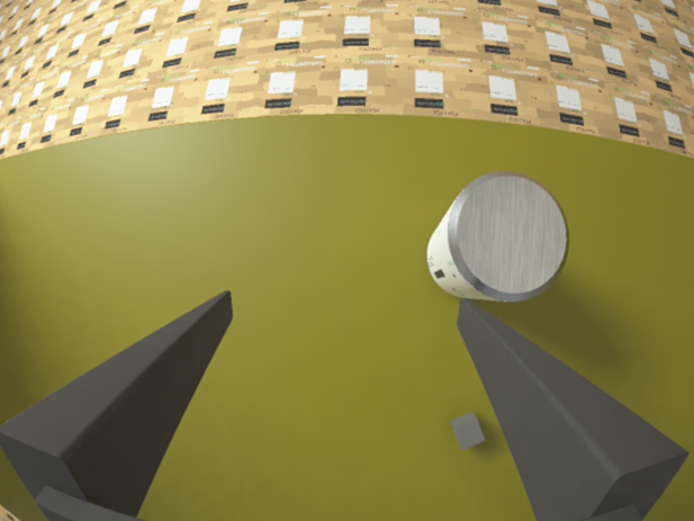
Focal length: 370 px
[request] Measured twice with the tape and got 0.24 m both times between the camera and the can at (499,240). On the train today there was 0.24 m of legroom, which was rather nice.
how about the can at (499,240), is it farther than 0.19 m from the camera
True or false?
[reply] true
